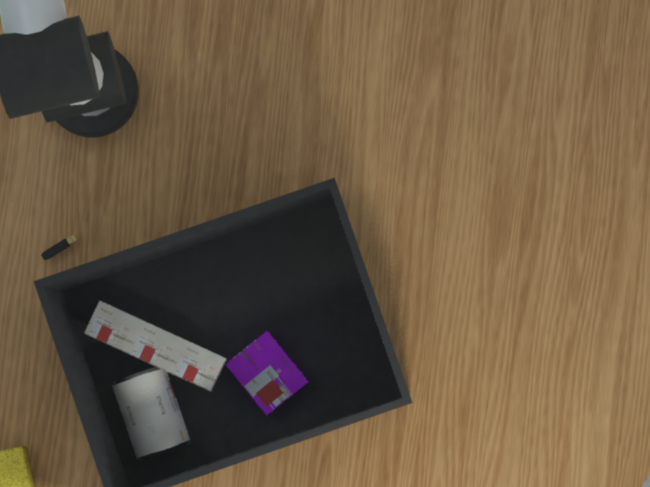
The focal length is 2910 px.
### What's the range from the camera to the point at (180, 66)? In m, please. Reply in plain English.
Seen from the camera, the point at (180, 66) lies at a depth of 3.89 meters.

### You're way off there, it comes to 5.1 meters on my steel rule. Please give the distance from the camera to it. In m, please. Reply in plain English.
The distance from the camera to the point at (180, 66) is 5.1 meters.

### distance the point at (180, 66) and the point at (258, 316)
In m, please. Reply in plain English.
Measured in 3D, the distance from the point at (180, 66) to the point at (258, 316) is 0.46 meters.

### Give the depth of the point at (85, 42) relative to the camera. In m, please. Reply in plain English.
The camera is separated from the point at (85, 42) by 4.28 meters.

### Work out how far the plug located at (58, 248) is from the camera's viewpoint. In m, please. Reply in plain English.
The camera sees the plug located at (58, 248) at a depth of 5.07 meters.

